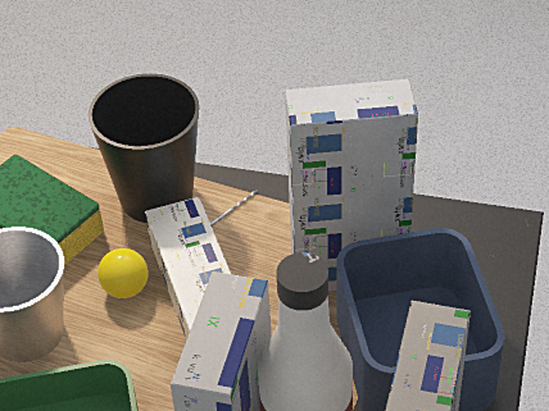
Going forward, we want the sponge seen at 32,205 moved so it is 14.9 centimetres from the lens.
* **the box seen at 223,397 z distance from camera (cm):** 75
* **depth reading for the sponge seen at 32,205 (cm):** 105.4
